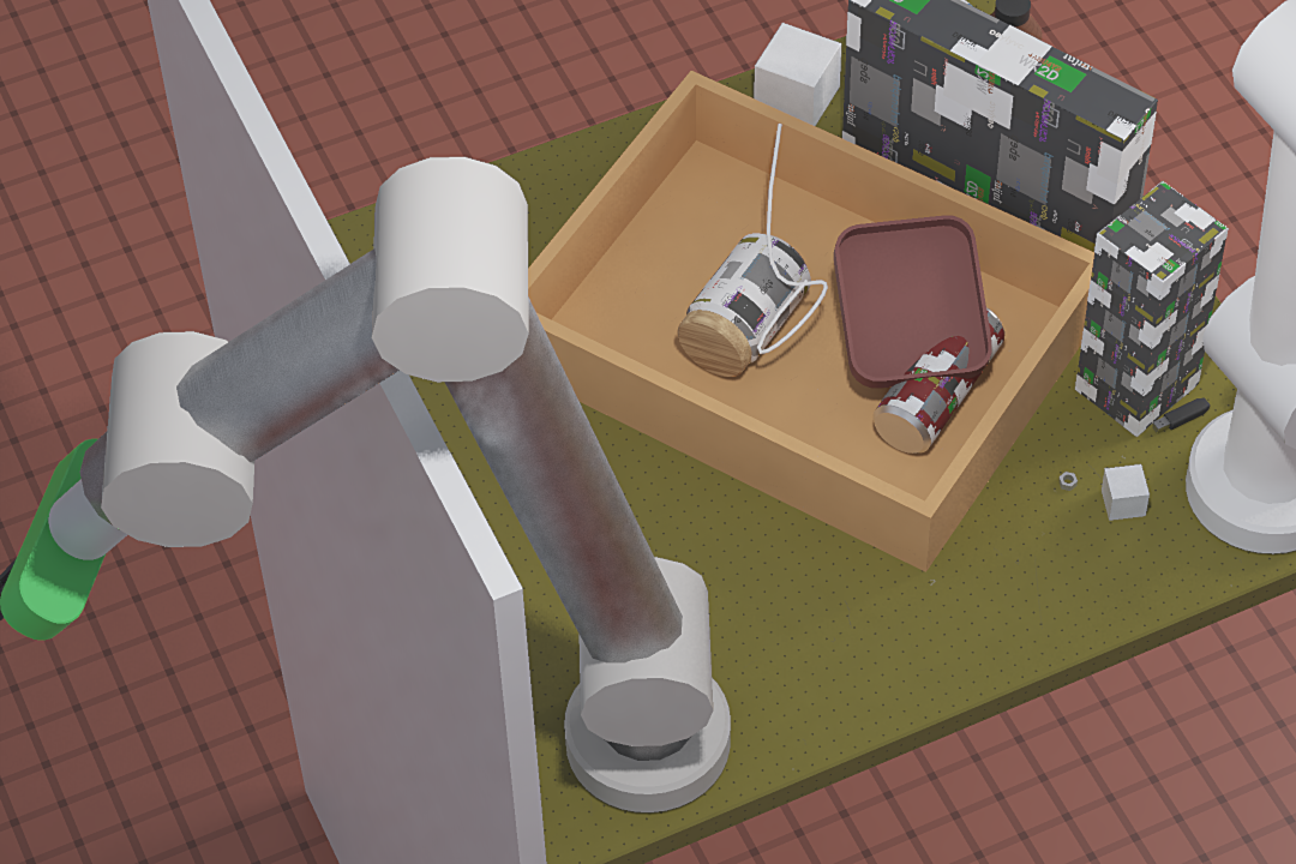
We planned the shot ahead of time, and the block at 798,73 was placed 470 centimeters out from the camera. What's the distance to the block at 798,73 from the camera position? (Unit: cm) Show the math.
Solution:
Distance from the camera = 470.0 cm (as stated)
So the depth is 470.0 cm.
